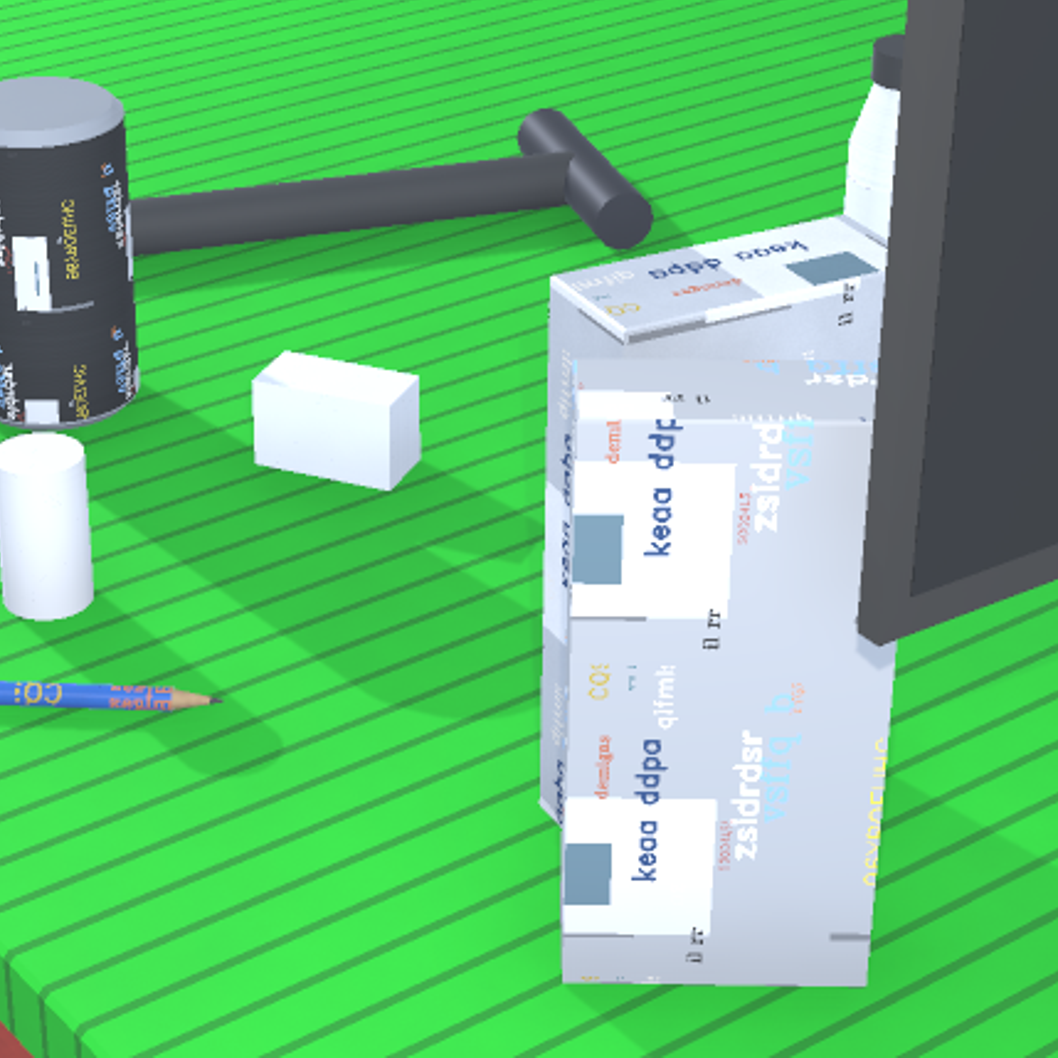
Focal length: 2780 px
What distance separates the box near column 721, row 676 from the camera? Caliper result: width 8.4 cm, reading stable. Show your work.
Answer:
Actual size ≈ 8.4 cm (your figure)
Edge pixels: (565, 668), (891, 676)
Size in the image = √((891 − 565)² + (676 − 668)²) = 326 px
Distance = focal length × actual size ÷ size in the image = 2780 × 8.4 ÷ 326 = 71.6 cm
